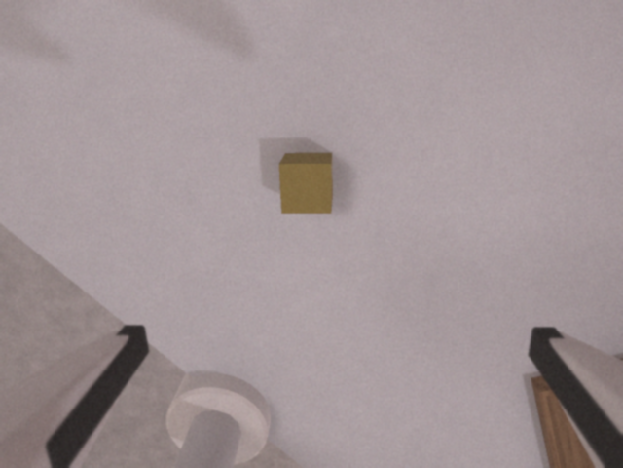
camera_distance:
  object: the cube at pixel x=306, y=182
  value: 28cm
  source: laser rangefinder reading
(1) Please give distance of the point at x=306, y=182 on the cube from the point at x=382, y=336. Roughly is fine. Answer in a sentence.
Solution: I get 15cm.
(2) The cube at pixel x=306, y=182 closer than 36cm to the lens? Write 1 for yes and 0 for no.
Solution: 1
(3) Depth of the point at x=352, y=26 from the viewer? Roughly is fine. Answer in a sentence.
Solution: That's 27cm.
